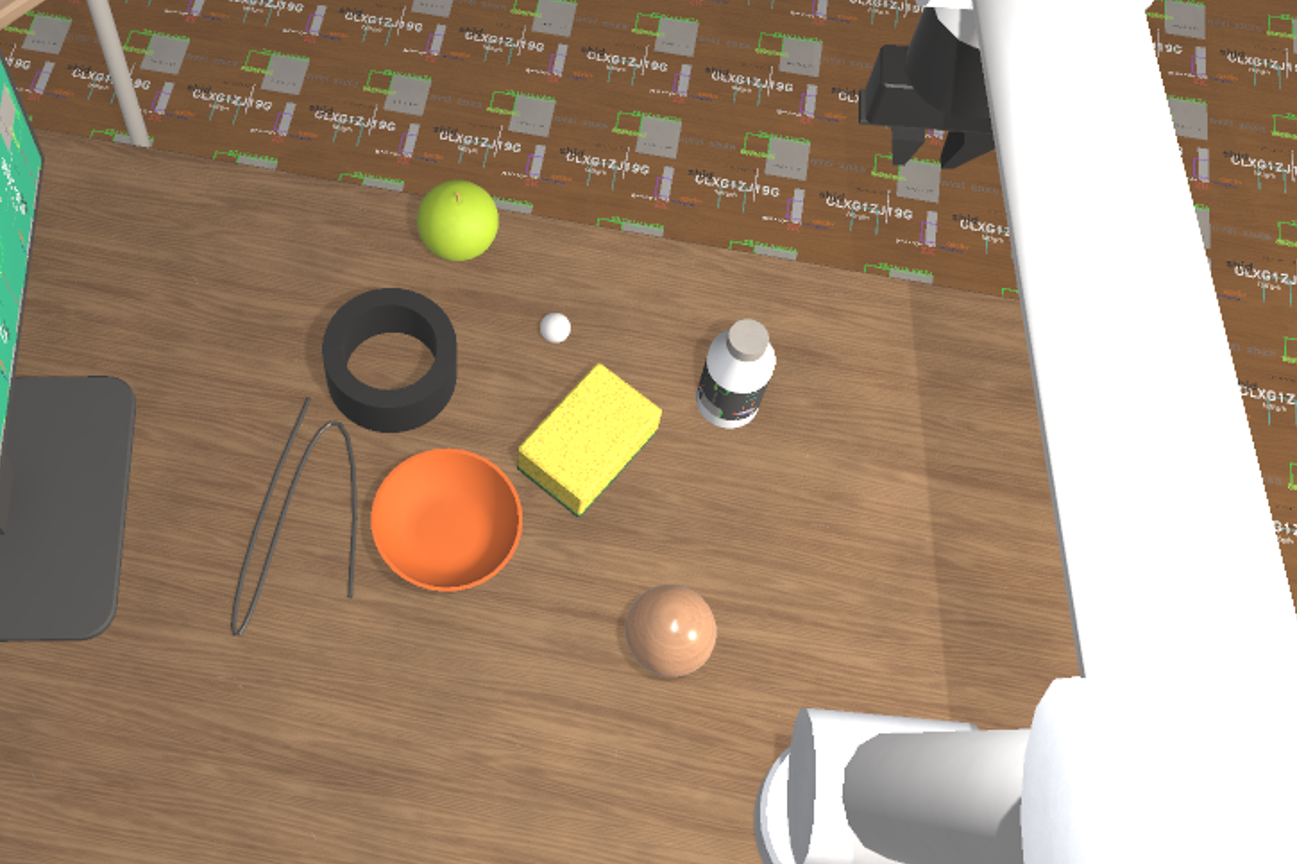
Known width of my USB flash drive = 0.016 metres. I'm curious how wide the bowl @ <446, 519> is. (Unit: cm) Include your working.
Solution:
Distance from the camera: about 123.0 cm
Edges: (371, 520), (521, 520)
Apparent size = 521 - 371 = 150 px
Focal length: about 1590 px
Physical size = distance from the camera * apparent size / focal length = 123.0 * 150 / 1590 = 11.6 cm
